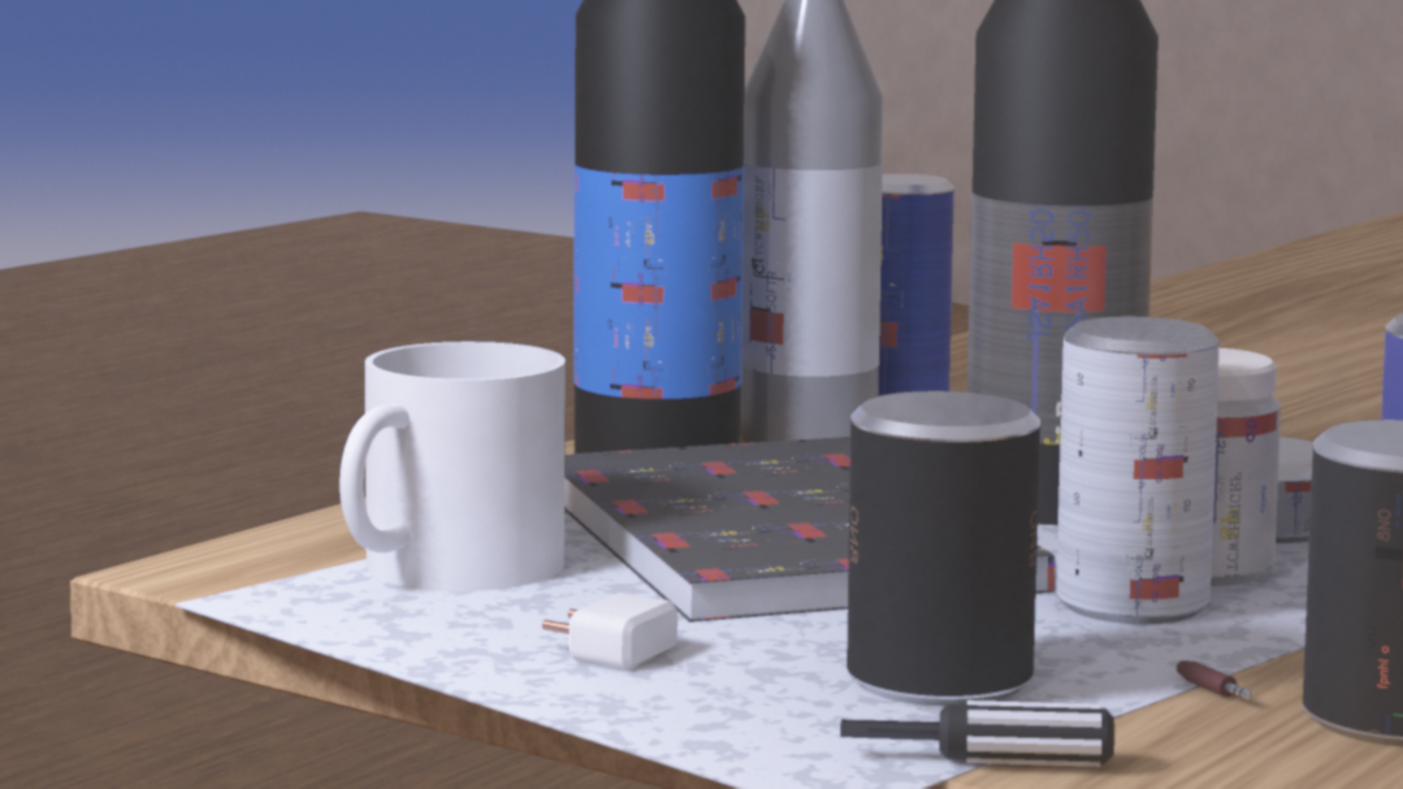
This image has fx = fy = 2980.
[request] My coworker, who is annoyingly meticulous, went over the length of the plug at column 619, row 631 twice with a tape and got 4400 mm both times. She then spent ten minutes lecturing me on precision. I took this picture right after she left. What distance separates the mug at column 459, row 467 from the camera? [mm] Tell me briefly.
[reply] Close to 1294 mm.
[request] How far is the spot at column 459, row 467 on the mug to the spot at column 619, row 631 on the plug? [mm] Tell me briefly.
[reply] Around 145 mm.
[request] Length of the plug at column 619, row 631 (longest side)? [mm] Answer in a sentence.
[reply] I think there's been a mix-up: it looks like 46 mm, not 4400 mm.
